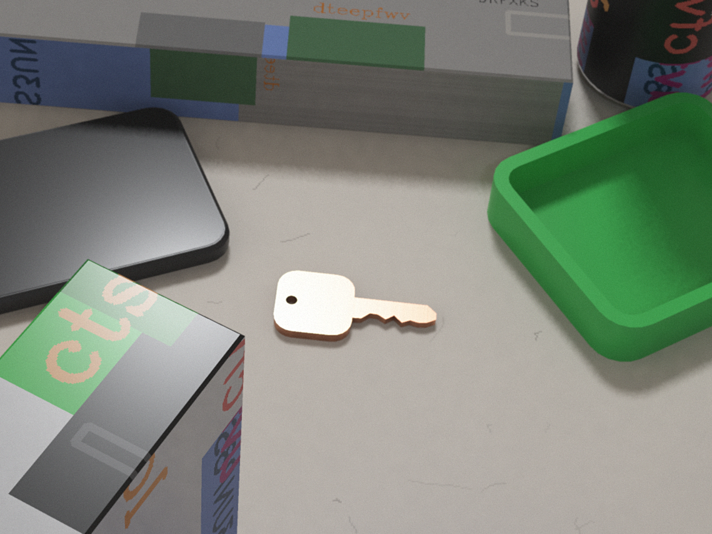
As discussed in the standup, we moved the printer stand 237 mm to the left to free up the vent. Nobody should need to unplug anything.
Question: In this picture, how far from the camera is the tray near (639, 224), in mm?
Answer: roughly 619 mm

